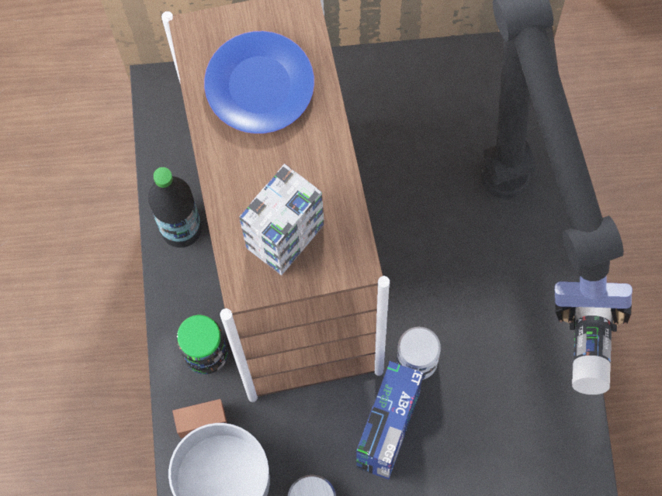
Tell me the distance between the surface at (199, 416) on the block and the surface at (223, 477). 0.12 metres
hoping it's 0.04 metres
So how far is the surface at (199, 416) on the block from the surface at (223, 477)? 0.12 metres
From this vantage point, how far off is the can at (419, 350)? 2.89 metres
